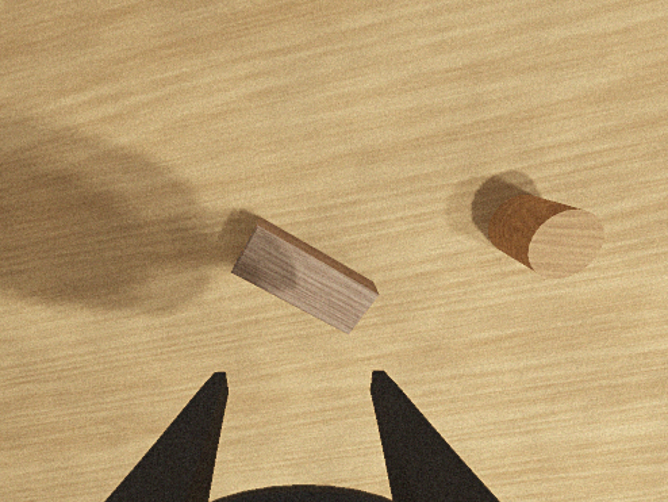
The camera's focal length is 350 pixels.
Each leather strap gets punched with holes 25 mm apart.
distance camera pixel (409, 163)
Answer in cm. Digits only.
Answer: 20.8
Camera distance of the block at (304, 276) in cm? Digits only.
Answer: 20.2
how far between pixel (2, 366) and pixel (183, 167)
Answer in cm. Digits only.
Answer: 20.8
